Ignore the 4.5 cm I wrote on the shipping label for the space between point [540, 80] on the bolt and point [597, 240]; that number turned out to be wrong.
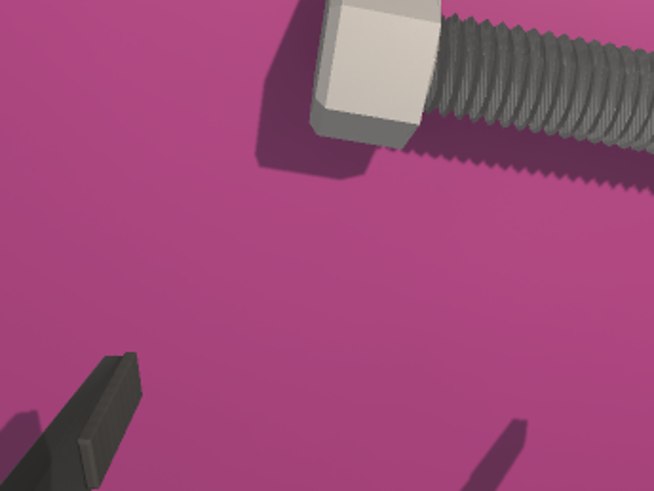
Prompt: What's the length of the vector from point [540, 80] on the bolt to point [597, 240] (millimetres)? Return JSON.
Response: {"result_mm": 54}

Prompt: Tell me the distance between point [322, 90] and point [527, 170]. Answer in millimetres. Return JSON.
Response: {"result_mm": 61}

